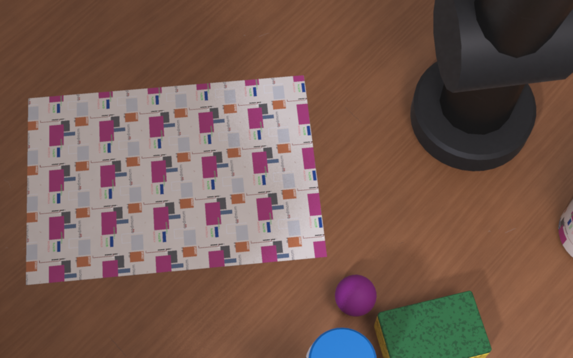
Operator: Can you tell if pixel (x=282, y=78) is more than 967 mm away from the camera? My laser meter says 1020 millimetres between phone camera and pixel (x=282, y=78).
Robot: Yes
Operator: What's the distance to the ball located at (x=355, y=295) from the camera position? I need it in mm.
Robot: 879 mm
